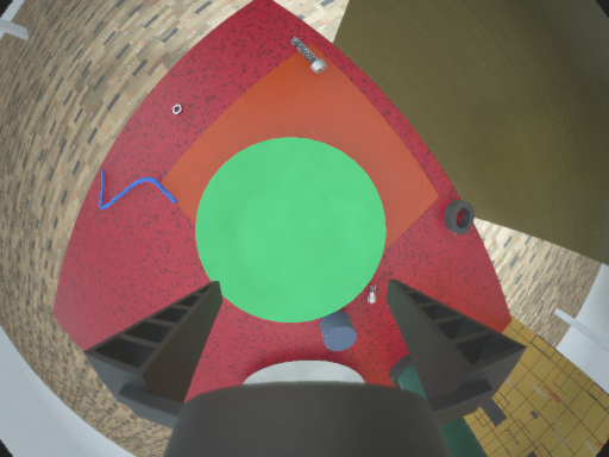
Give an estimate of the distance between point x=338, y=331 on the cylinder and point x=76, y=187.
Approx. 1435 millimeters.
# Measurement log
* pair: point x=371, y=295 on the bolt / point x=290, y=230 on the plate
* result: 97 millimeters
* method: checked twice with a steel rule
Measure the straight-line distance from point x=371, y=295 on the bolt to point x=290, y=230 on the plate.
97 millimeters.
